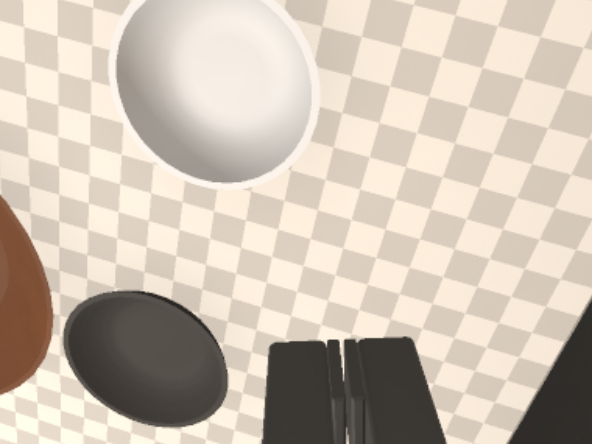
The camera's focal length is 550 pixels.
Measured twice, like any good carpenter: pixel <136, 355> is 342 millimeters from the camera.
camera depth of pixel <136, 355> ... 342 millimeters.
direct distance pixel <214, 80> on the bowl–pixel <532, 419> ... 1232 millimeters.
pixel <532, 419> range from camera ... 1225 millimeters.
